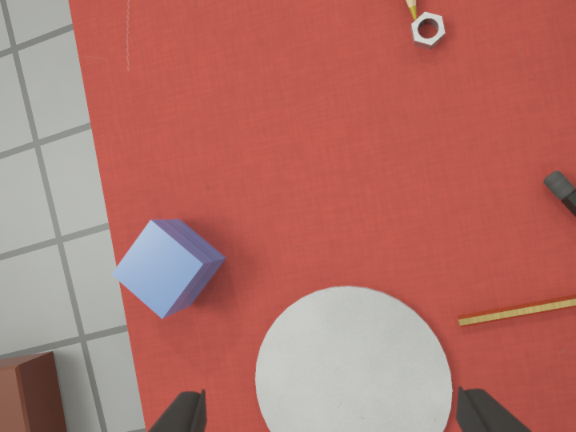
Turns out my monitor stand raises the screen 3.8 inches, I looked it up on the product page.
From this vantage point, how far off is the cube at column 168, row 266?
about 8.4 inches

